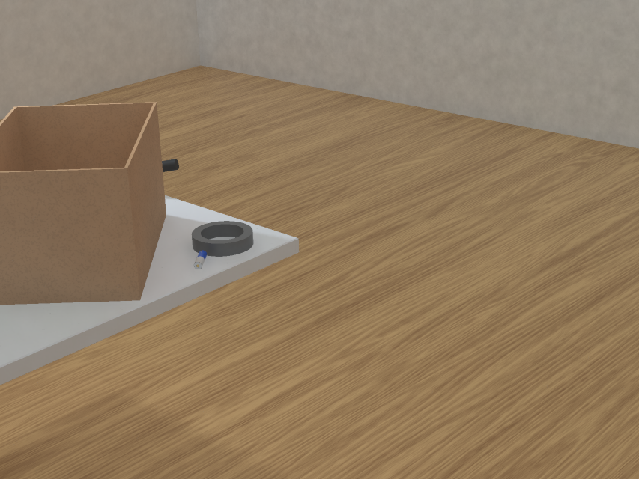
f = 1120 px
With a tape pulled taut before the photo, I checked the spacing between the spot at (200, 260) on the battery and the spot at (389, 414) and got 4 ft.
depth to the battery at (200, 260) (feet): 6
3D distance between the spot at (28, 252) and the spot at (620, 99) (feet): 12
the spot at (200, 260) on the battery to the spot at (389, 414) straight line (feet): 4
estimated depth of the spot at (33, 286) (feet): 6
